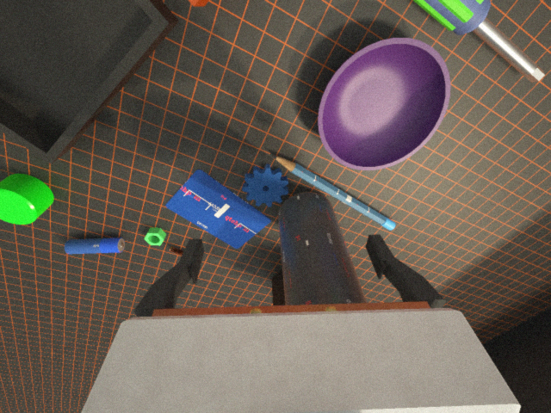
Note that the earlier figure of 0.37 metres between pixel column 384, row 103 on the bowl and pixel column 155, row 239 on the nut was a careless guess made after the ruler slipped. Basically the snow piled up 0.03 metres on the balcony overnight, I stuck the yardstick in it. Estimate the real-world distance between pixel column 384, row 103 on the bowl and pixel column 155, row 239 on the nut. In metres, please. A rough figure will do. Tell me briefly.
Around 0.24 metres.
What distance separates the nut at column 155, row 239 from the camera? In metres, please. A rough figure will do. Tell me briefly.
0.27 metres or so.
